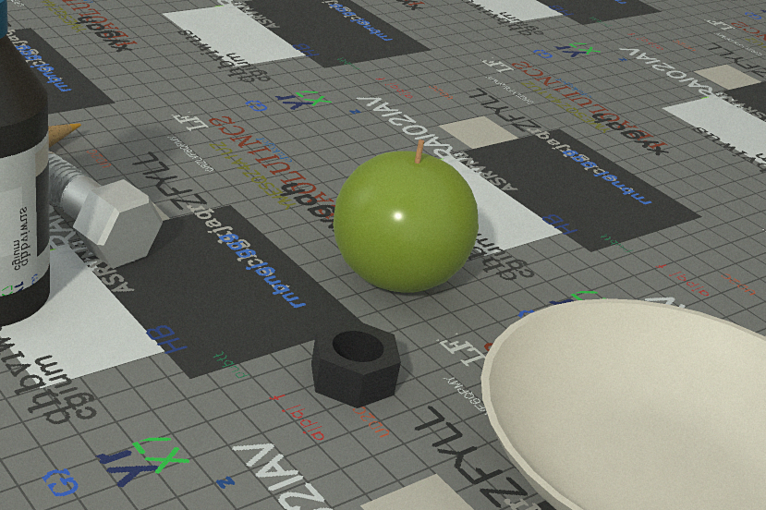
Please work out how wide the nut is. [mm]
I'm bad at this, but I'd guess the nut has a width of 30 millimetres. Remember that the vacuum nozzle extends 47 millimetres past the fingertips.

34 millimetres

